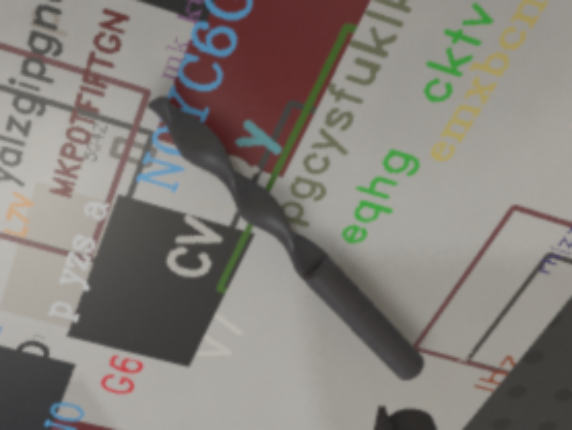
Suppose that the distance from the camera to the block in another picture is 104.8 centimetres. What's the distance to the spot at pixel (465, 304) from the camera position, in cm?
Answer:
Approx. 17.7 centimetres.
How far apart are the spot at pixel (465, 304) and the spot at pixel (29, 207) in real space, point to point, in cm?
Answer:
Approx. 10.3 centimetres.
